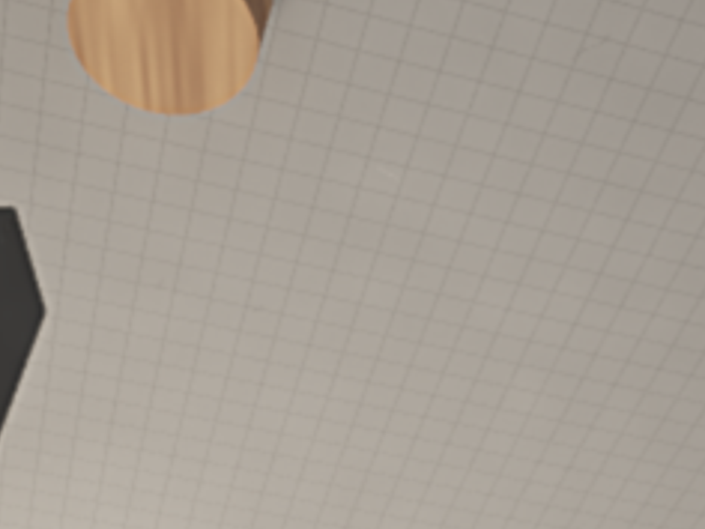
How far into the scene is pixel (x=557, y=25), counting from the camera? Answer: 23.8 cm
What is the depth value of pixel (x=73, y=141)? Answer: 26.9 cm
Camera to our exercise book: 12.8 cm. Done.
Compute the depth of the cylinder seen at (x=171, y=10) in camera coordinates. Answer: 21.8 cm
